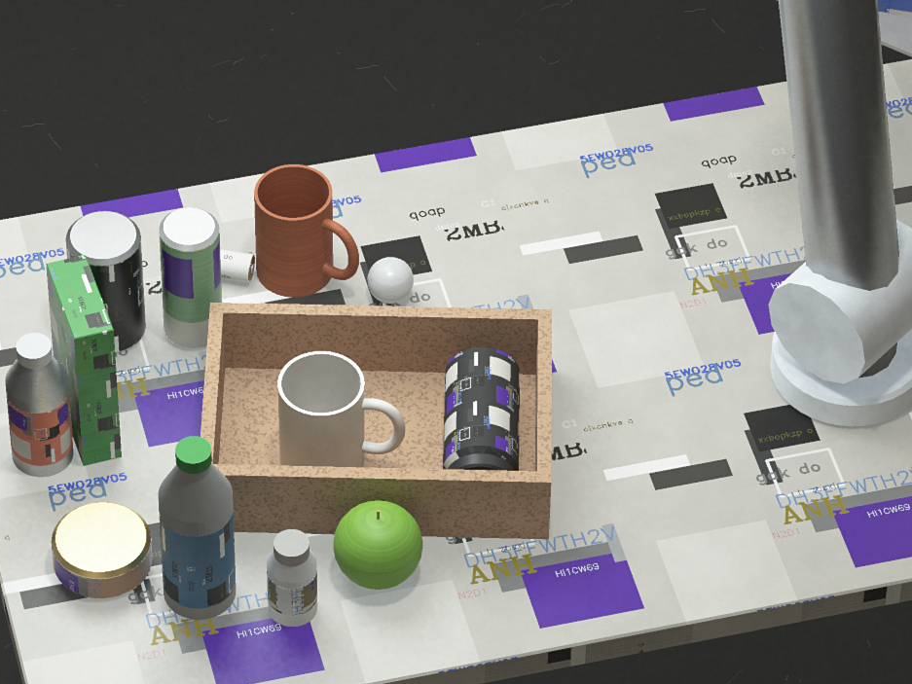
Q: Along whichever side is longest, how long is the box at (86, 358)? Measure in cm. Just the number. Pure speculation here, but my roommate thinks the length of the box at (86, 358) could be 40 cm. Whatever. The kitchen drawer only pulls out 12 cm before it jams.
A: 19
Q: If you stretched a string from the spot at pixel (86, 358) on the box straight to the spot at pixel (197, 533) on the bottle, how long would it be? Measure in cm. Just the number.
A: 20
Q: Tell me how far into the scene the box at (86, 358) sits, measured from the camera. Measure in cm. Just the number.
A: 383
